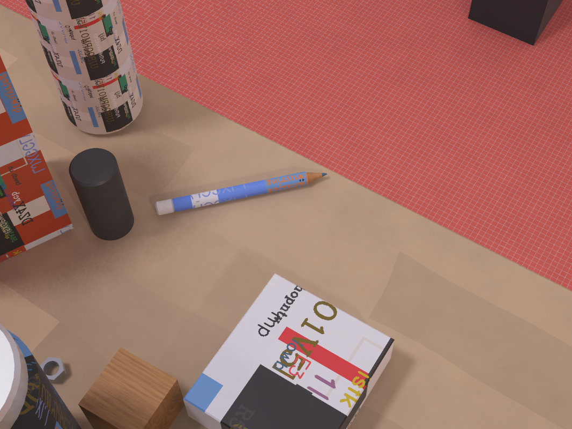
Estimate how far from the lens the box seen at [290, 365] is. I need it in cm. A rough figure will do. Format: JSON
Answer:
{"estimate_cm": 46}
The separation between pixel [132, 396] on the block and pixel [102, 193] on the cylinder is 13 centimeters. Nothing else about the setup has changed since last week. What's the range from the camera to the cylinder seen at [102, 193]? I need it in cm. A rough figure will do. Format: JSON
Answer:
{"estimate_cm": 53}
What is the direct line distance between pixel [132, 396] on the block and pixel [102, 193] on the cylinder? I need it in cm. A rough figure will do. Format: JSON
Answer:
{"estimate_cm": 13}
